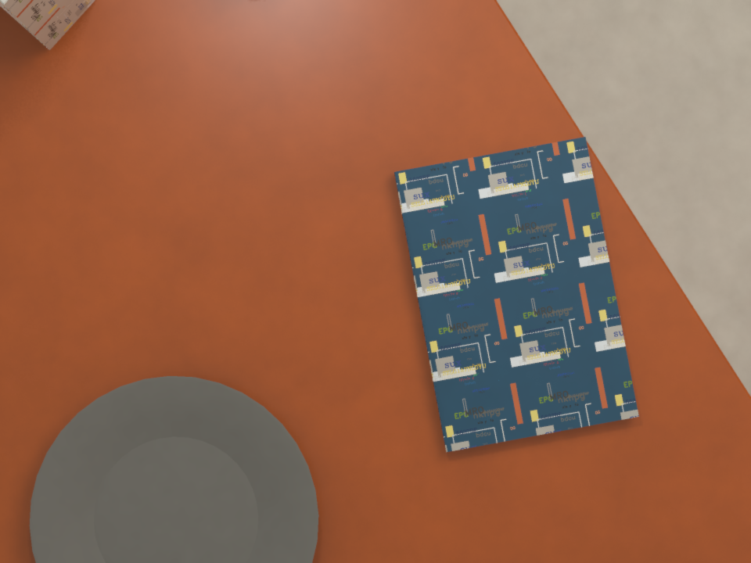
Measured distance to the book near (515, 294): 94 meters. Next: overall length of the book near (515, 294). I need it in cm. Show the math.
94 meters can't be right, so I'll go by the picture.
Depth ≈ 167.6 cm
Endpoints: (490, 154), (542, 434)
Apparent span = √((542 - 490)² + (434 - 154)²) = 285 px
Focal length ≈ 1990 px
Actual span = depth · apparent span / focal length = 167.6 · 285 / 1990 = 24.0 cm
